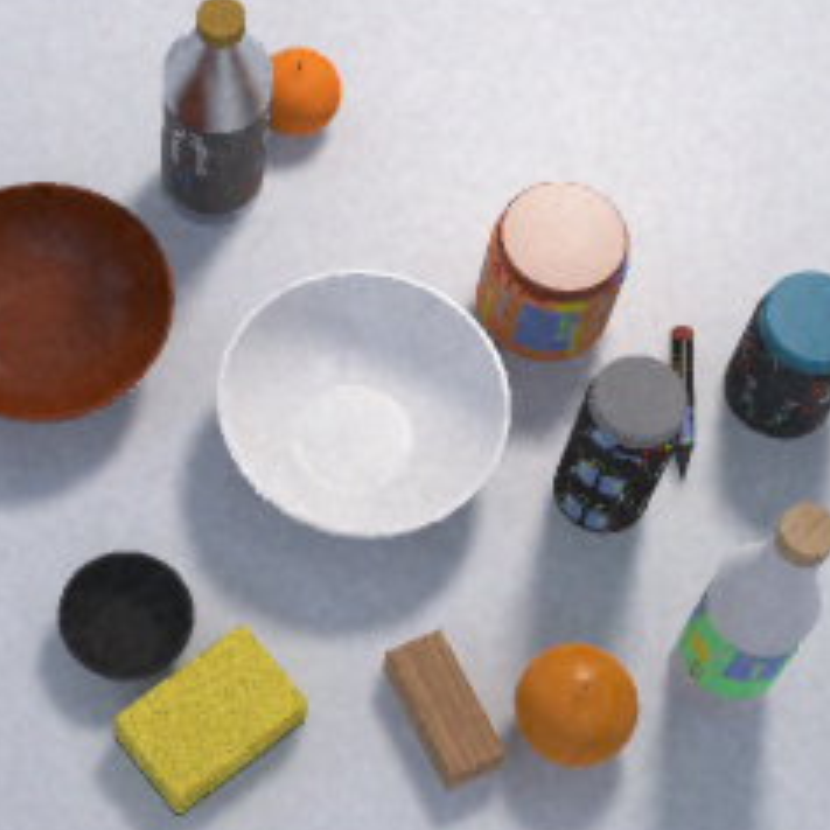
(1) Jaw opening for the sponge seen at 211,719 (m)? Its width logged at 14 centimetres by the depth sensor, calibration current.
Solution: 0.14
